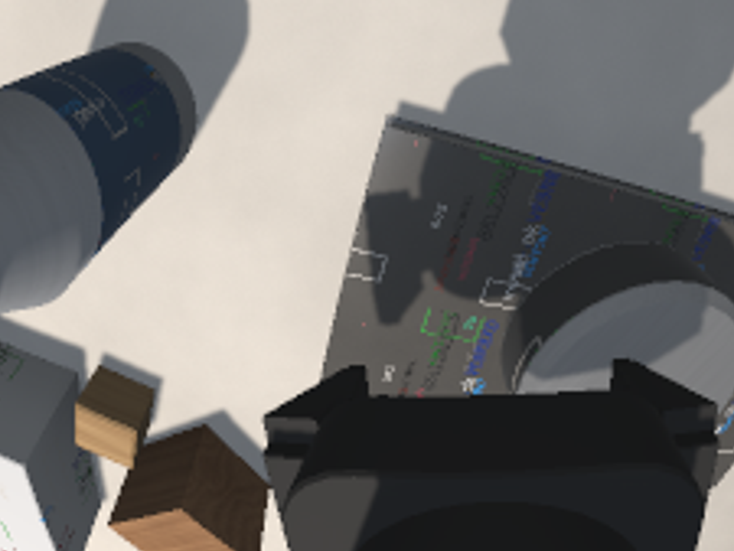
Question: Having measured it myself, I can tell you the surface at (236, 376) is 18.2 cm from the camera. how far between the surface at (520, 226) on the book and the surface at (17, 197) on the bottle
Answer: Approximately 11.3 cm.

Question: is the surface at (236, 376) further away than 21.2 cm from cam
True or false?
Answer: False.

